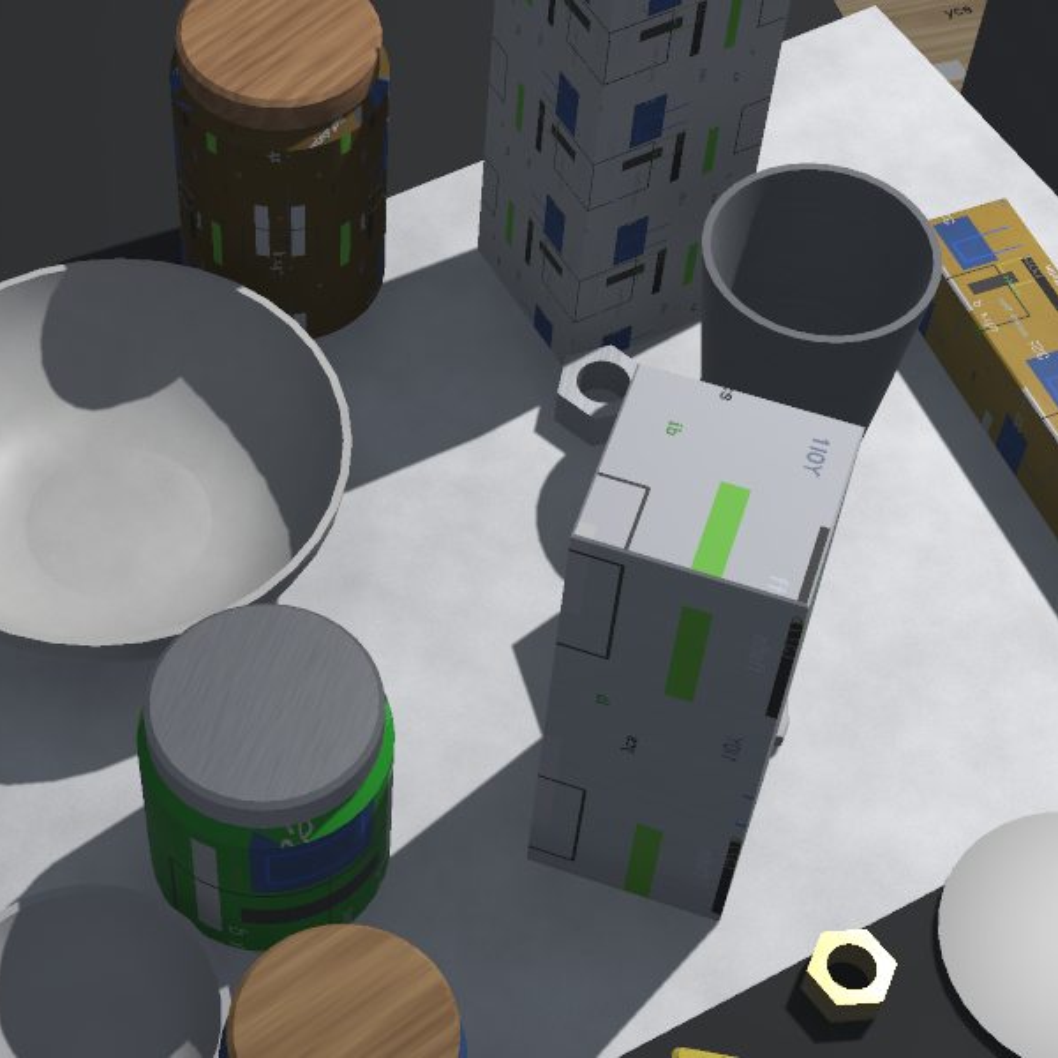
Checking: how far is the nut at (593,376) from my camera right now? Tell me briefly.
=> Maybe 943 millimeters.
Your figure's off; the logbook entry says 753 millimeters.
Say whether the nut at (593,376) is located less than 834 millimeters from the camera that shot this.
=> yes
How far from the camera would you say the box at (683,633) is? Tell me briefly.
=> That's 555 millimeters.
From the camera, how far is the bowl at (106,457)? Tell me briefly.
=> 736 millimeters.
